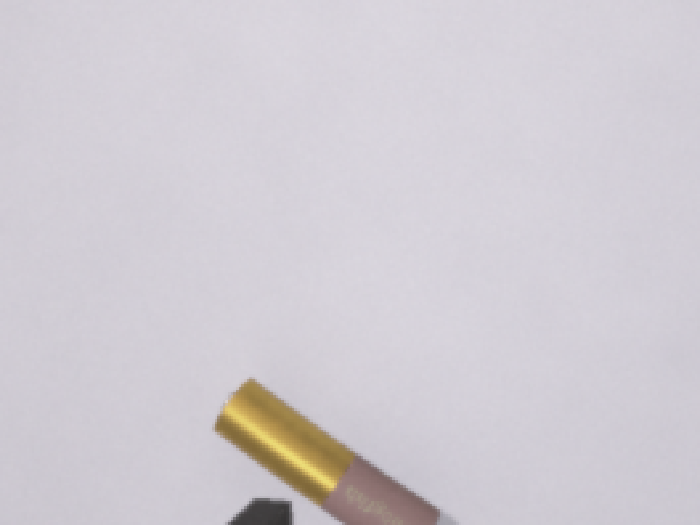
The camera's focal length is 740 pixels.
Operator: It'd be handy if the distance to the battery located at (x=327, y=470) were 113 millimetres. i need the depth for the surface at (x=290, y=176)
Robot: Around 158 millimetres.
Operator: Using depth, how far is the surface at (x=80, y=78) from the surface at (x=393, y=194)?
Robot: Close to 81 millimetres.
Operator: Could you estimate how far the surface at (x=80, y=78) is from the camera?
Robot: It's 167 millimetres away.
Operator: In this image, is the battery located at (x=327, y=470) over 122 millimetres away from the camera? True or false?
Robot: True
